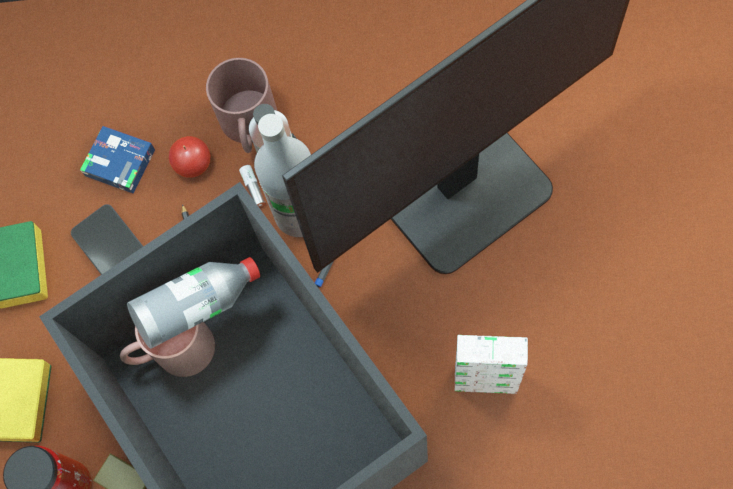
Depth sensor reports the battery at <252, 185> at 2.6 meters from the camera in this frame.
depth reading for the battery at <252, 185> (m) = 2.6
